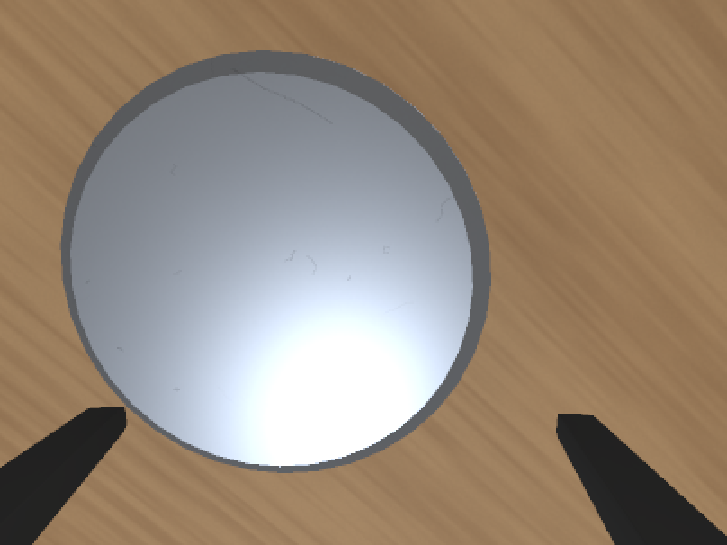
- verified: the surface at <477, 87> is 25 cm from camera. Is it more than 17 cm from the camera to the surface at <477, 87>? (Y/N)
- Y
